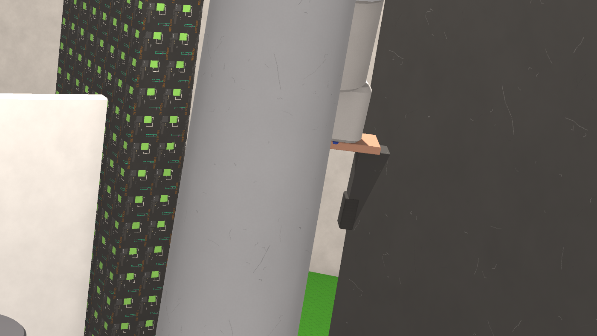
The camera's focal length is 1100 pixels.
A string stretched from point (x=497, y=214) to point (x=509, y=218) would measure 17mm.
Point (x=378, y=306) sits 1160mm from the camera.
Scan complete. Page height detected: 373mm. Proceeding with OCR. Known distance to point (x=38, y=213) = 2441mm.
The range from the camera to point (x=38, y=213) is 2441mm.
